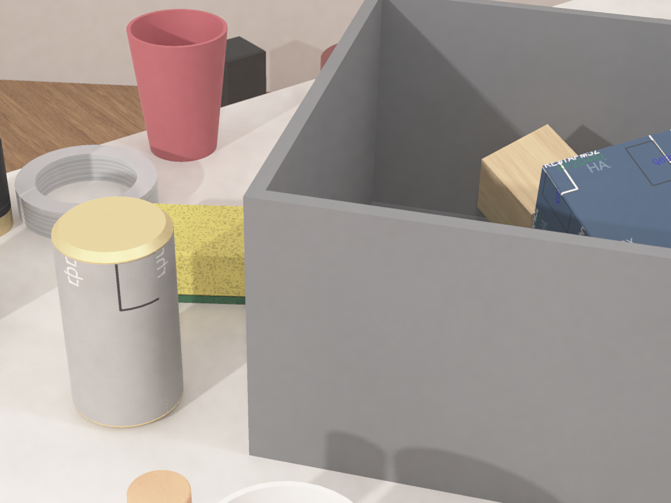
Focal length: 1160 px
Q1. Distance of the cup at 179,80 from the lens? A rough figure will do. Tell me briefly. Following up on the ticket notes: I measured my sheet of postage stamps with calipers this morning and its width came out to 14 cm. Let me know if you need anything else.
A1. The depth is 90 cm.

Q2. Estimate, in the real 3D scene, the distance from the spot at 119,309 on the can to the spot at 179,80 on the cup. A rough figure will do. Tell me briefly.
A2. Roughly 32 cm in a straight line.

